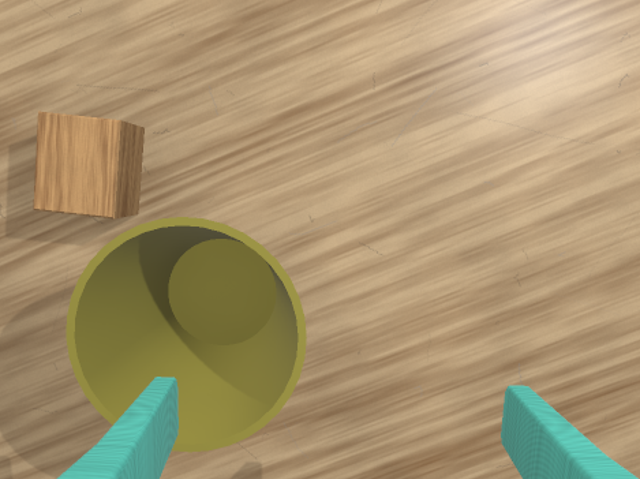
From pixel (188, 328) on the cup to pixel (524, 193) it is 178 mm.
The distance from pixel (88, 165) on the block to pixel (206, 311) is 90 mm.
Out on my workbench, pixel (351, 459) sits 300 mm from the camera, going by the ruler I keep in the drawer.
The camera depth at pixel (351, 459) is 300 mm.
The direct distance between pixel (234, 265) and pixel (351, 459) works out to 118 mm.
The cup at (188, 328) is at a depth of 288 mm.
